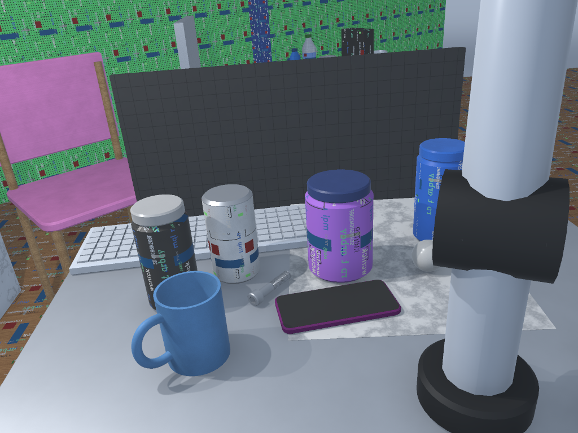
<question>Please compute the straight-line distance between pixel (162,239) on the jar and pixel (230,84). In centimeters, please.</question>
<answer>61.1</answer>
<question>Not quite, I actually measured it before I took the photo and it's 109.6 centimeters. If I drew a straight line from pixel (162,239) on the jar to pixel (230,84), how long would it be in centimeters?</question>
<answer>109.6</answer>
